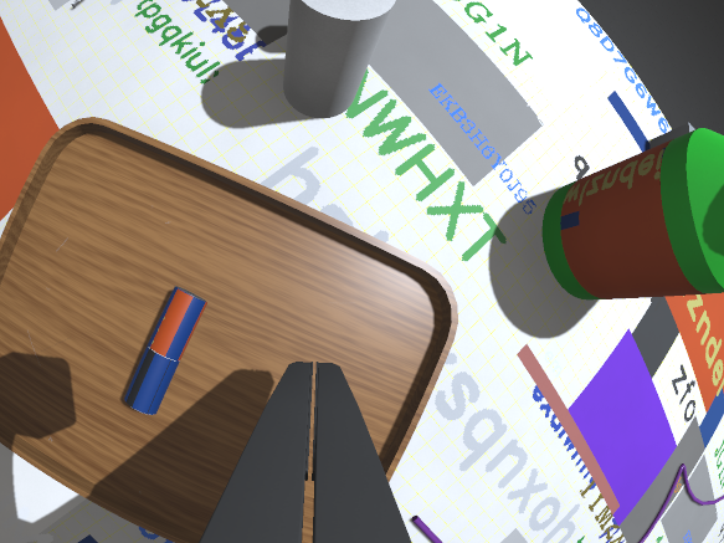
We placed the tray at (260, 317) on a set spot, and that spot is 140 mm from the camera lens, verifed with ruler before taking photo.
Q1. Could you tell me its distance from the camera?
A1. That's given as 140 mm.

